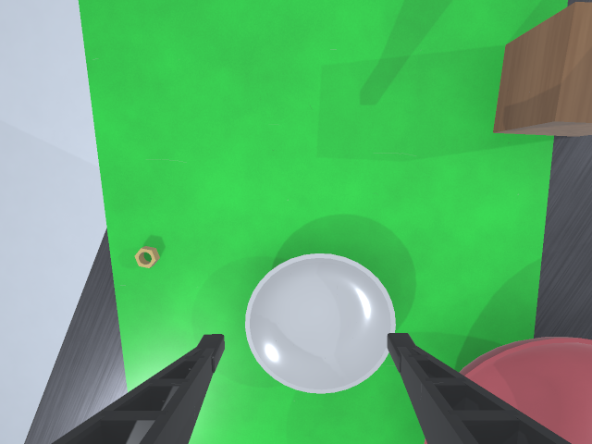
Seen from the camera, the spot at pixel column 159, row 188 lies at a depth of 218 millimetres.
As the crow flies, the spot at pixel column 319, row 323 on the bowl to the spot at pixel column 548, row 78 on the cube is 190 millimetres.
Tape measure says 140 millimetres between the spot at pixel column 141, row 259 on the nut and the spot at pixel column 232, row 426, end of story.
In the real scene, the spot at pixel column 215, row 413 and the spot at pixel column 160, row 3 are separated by 276 millimetres, point to point.
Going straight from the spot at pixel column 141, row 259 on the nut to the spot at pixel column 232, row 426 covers 140 millimetres.
